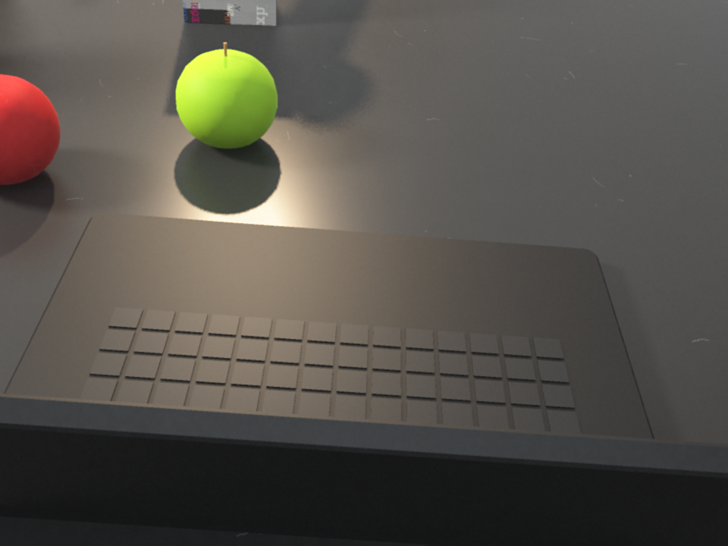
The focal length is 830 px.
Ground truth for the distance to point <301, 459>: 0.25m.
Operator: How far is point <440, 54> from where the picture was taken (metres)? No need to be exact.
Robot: roughly 1.01m
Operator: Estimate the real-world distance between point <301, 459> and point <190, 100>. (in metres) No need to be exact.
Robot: roughly 0.56m
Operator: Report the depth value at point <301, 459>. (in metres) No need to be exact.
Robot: 0.25m
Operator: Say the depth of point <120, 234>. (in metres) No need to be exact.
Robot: roughly 0.66m
